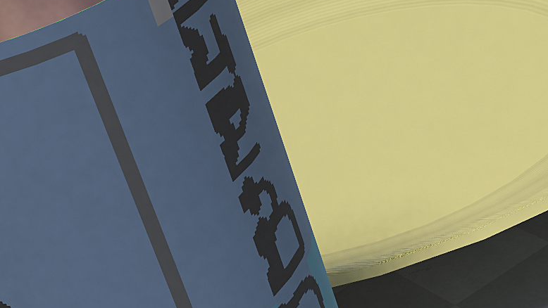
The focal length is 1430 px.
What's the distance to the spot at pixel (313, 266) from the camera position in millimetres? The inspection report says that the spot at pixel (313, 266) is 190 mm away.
190
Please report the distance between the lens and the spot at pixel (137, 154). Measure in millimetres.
164
